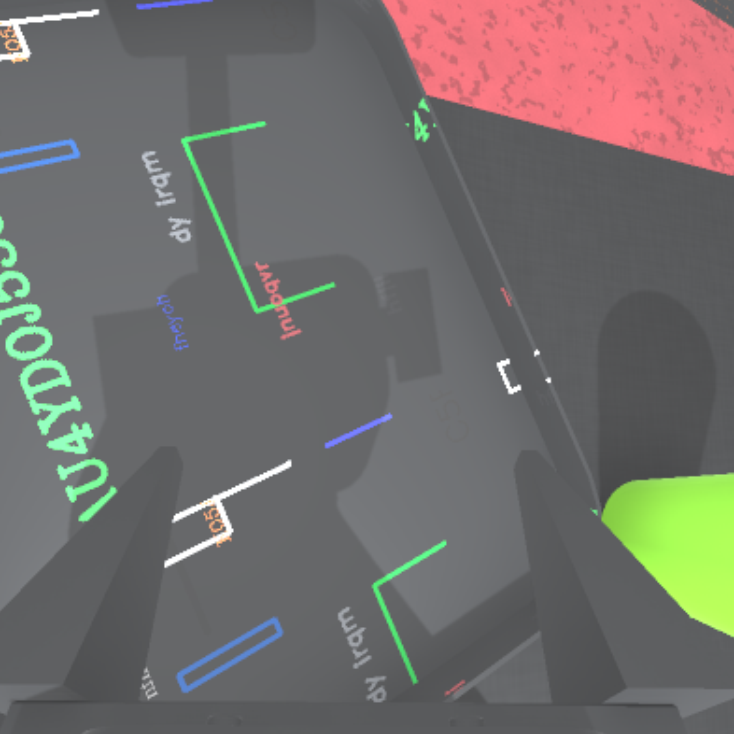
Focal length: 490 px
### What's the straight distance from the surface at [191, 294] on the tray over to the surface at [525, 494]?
14 cm

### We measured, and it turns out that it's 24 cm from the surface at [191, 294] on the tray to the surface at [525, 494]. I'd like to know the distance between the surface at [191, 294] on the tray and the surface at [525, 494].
24 cm

